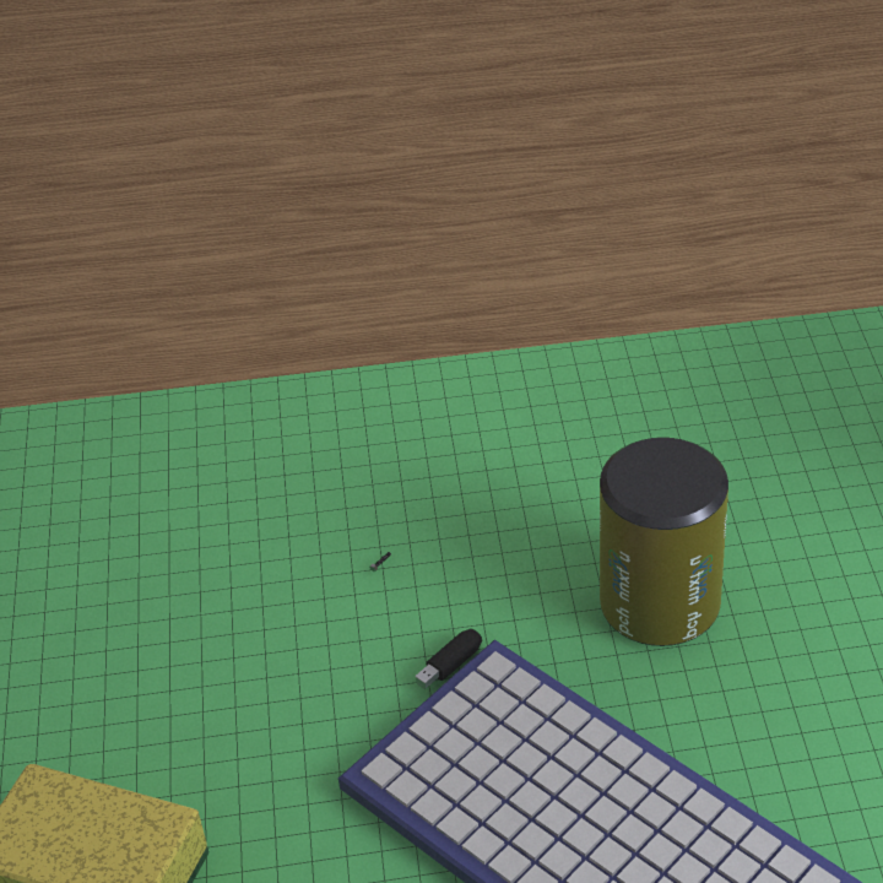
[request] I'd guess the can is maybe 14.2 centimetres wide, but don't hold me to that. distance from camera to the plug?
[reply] ~107.5 centimetres
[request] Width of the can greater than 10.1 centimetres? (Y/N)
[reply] N
